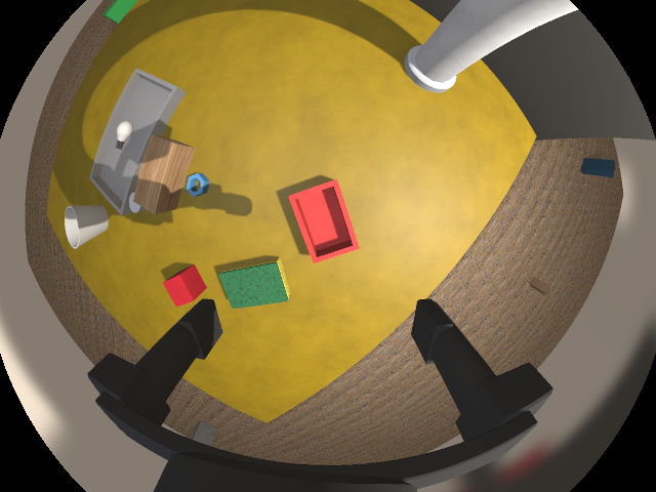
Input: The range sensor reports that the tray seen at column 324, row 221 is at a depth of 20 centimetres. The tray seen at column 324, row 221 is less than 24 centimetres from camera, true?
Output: Yes.
